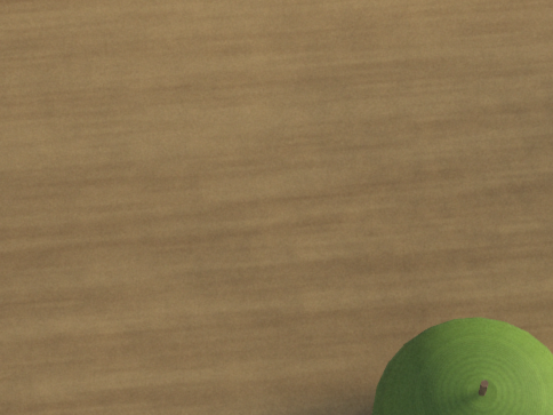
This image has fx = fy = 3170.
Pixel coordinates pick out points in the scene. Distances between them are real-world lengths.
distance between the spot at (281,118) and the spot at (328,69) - 26 millimeters
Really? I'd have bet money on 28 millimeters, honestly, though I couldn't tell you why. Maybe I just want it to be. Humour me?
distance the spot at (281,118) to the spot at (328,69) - 26 millimeters
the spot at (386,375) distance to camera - 1068 millimeters
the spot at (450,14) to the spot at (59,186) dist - 158 millimeters
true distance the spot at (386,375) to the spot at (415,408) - 22 millimeters
